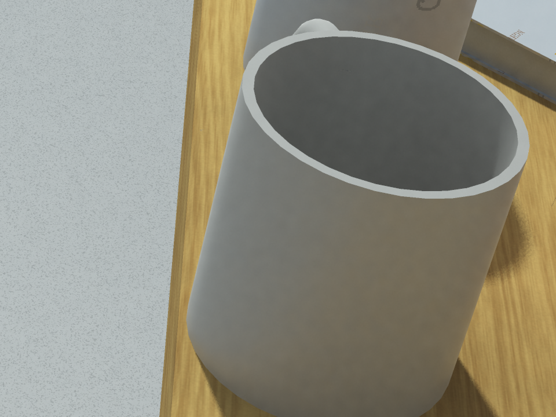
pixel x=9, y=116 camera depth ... 212.2 cm
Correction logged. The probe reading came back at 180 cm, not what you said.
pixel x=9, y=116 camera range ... 180 cm
